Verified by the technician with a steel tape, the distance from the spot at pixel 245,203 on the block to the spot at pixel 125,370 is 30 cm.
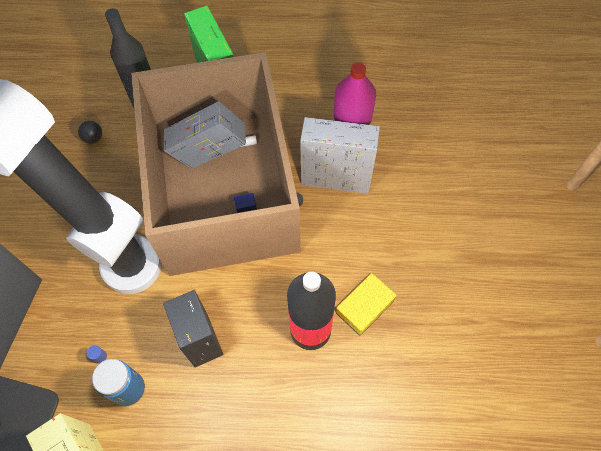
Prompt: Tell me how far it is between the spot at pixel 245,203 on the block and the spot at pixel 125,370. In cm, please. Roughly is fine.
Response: 30

